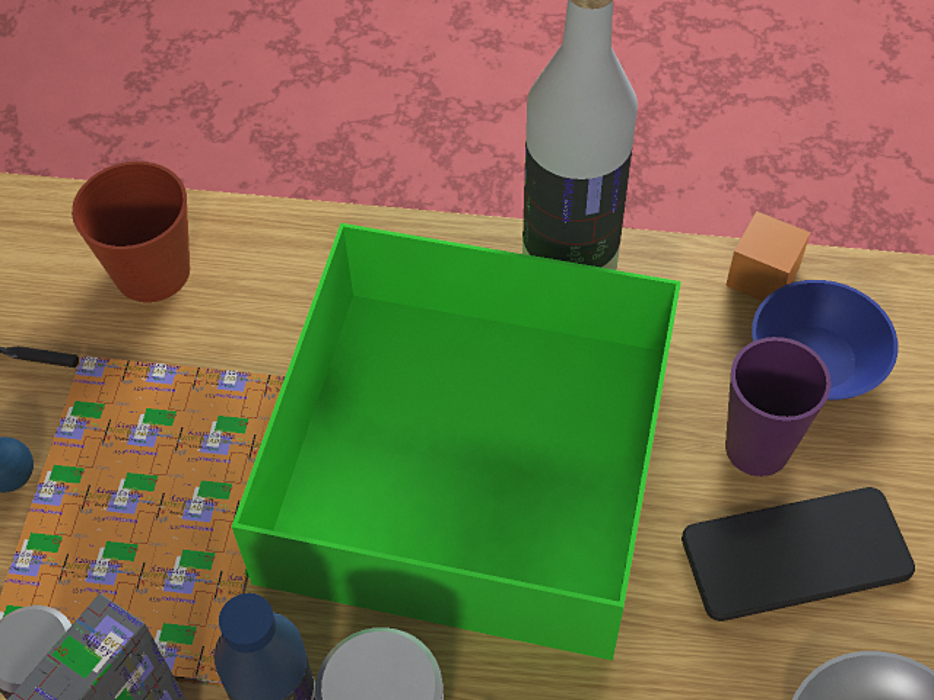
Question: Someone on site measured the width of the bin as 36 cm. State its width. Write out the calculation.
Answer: Actual span = 36.0 cm, as given
There's nothing to calculate: the width is 36.0 cm.
